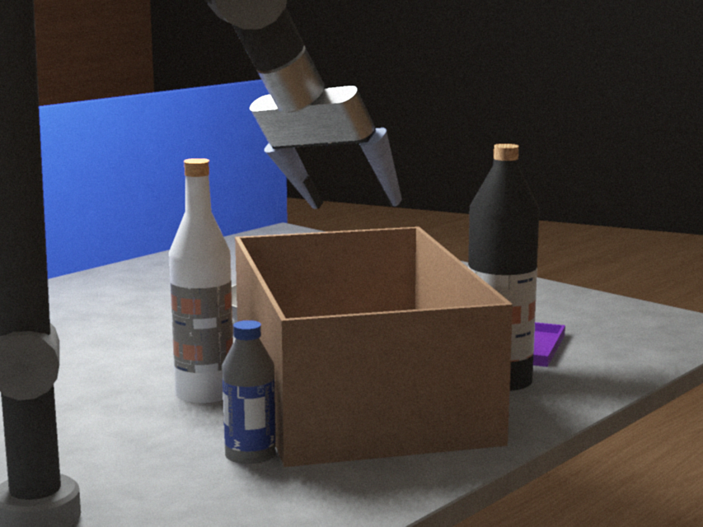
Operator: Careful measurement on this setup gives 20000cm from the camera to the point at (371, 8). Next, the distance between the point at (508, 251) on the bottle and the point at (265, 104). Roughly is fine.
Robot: 47cm
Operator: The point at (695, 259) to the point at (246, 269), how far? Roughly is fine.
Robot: 327cm
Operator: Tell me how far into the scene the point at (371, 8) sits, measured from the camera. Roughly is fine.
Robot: That 20000cm doesn't fit this picture. I'd estimate 519cm.
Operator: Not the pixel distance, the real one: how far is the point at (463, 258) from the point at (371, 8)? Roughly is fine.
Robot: 130cm
